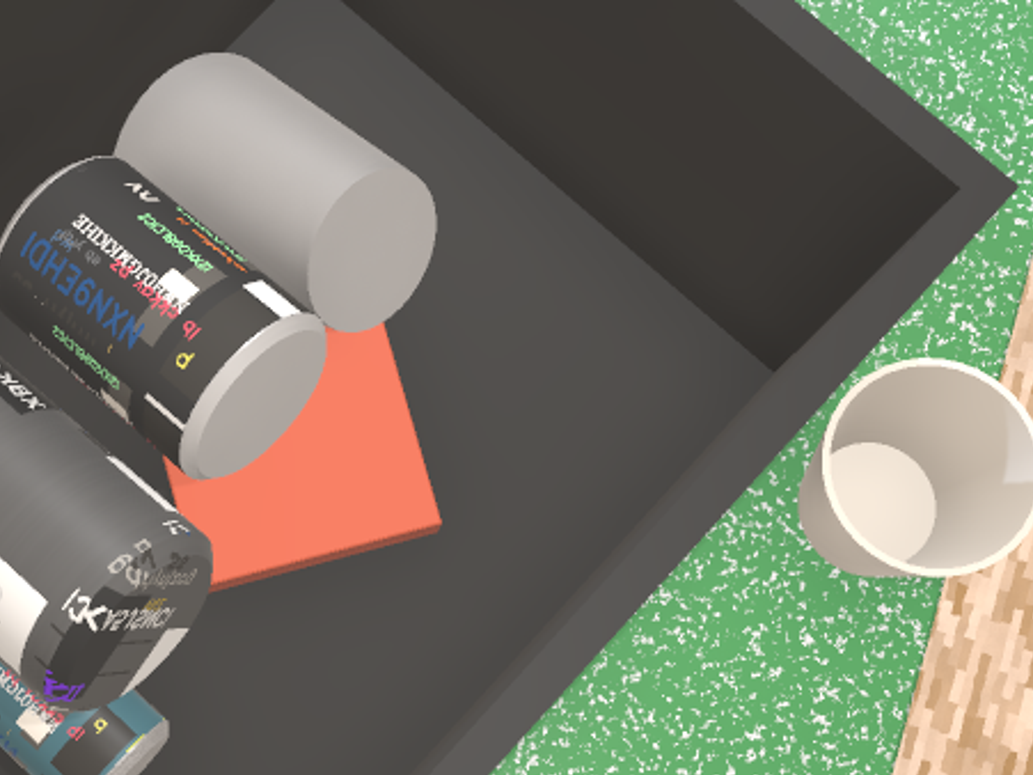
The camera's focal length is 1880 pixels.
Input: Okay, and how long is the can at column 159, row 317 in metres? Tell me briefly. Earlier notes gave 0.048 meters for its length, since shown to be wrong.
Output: Around 0.125 meters long.
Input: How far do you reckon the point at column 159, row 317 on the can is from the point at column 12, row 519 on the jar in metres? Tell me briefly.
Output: About 0.087 meters apart.
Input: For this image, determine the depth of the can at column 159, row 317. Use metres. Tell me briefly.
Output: Around 0.656 meters.
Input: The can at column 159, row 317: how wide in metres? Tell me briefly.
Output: That'd be about 0.071 meters.
